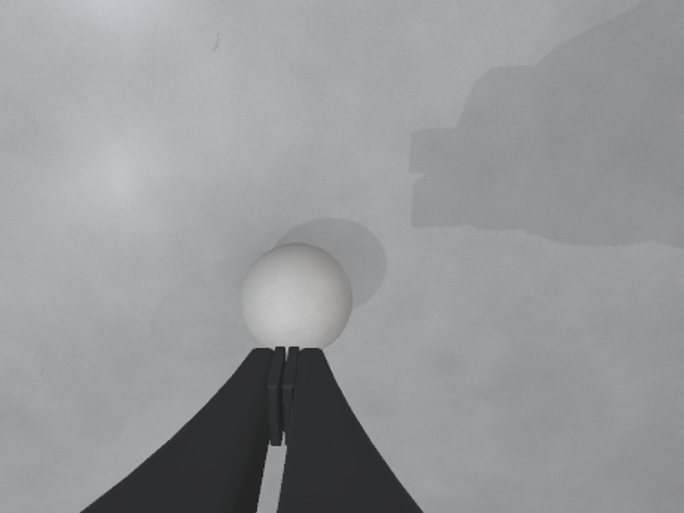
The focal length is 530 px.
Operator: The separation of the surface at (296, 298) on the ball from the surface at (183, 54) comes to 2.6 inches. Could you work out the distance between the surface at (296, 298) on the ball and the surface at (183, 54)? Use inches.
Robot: 2.6 inches.
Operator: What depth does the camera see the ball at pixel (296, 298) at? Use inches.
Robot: 4.9 inches.
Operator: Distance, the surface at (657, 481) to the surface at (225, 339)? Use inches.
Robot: 6.3 inches.
